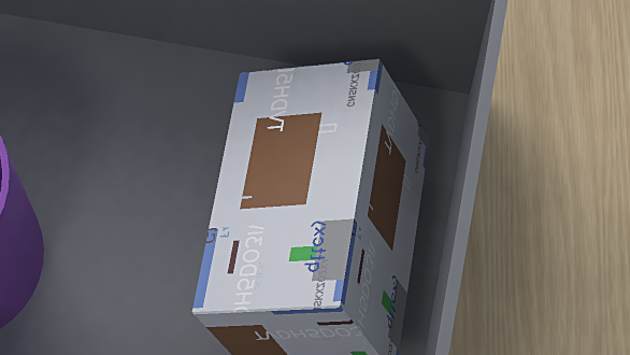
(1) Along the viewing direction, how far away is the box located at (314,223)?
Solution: Approx. 32 inches.
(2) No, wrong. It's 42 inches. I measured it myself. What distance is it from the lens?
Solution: 42 inches.
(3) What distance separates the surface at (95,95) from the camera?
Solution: Approx. 49 inches.
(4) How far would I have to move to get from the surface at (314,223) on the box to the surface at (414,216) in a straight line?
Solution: Approx. 4 inches.
